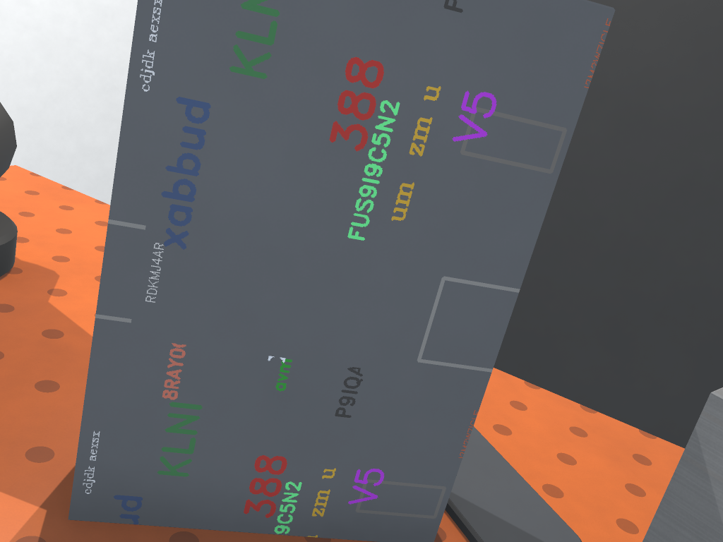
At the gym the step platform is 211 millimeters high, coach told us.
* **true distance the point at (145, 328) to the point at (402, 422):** 135 millimeters
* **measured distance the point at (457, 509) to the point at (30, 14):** 2702 millimeters
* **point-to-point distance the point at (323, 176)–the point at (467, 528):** 225 millimeters
